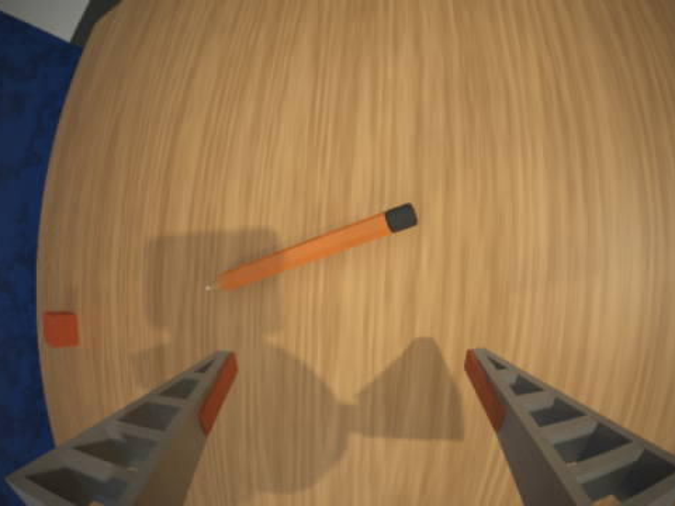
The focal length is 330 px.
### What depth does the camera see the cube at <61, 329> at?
Around 232 millimeters.

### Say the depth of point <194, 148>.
Depth: 193 millimeters.

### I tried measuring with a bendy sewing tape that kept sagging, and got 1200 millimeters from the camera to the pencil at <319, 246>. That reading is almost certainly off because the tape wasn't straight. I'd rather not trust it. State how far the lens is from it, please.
144 millimeters.

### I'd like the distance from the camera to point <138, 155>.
Somewhere near 220 millimeters.

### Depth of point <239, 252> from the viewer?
Maybe 172 millimeters.

